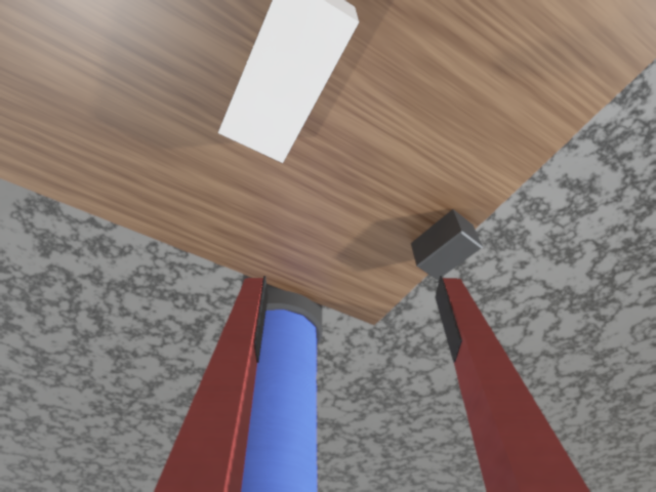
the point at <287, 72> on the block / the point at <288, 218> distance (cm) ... 13.7
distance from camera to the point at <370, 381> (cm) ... 195.3
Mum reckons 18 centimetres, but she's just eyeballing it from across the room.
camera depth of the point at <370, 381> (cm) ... 195.3
